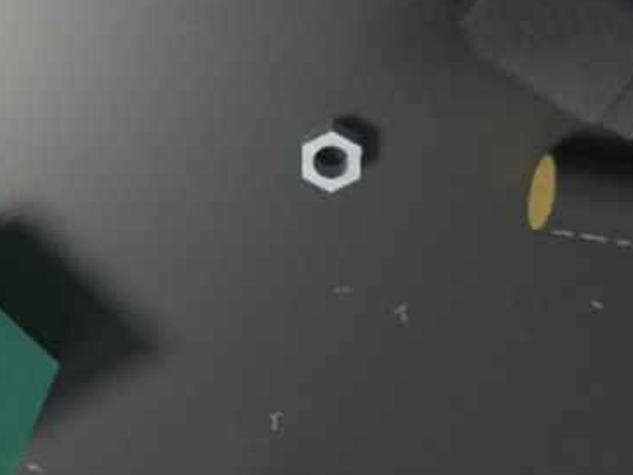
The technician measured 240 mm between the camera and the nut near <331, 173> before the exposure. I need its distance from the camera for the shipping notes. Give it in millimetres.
240 mm
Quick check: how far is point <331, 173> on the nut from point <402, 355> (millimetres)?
64 mm
